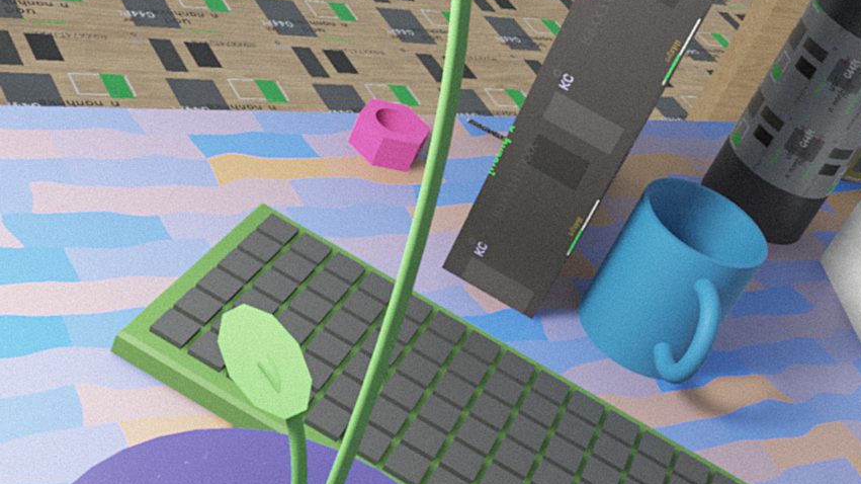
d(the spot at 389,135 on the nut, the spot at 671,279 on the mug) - 184 mm
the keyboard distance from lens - 586 mm
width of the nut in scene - 39 mm
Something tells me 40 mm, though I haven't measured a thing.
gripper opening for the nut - 39 mm
